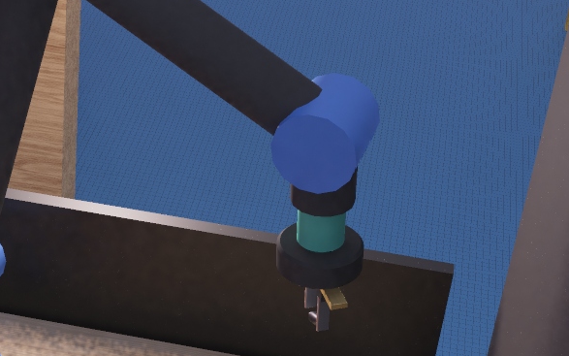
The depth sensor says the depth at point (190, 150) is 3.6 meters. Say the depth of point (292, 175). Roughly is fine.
1.2 meters from the camera.
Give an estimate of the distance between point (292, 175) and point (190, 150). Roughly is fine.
Straight line: 2.4 meters.
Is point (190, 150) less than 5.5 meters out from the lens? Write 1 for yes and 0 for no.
1
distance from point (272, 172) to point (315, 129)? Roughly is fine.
Straight line: 2.3 meters.
